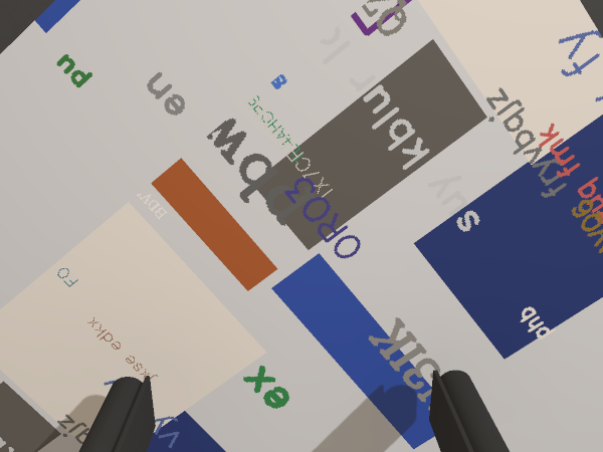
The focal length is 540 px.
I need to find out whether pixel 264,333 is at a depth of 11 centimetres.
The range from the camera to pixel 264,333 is 15 centimetres.
